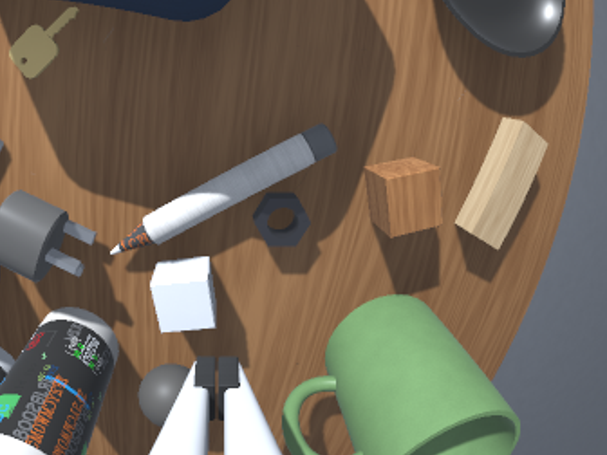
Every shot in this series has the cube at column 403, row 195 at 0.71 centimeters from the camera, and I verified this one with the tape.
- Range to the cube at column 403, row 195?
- It looks closer to 18.8 centimeters, so I'd double-check that 0.71 centimeters.
